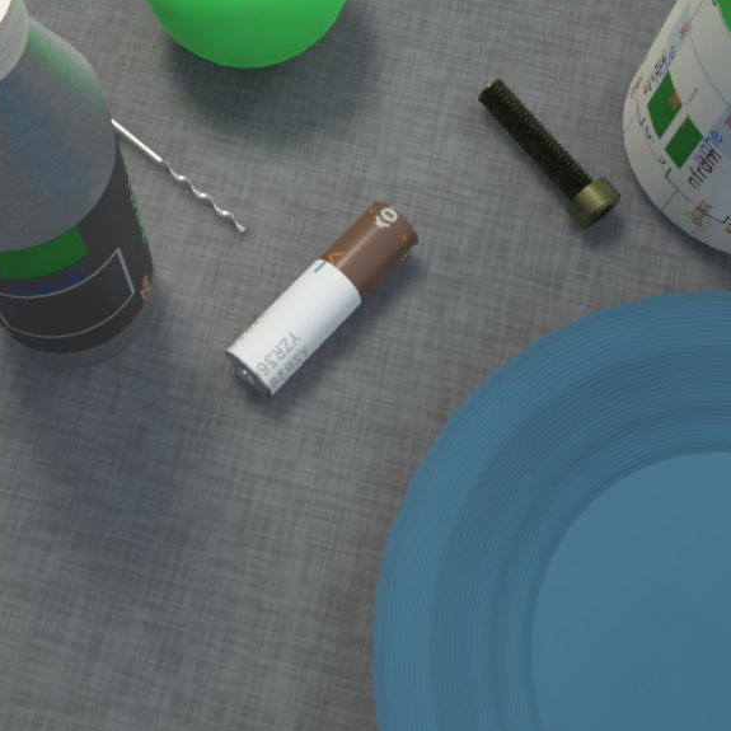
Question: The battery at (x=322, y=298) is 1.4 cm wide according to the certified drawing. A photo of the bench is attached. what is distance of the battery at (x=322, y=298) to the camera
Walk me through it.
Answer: Physical span ≈ 1.4 cm, as given
Edge pixels: (301, 275), (344, 318)
Span in the image = √((344 − 301)² + (318 − 275)²) = 61 px
Focal length ≈ 1100 px
Depth = focal length × physical span / span in the image = 1100 × 1.4 / 61 = 25.2 cm
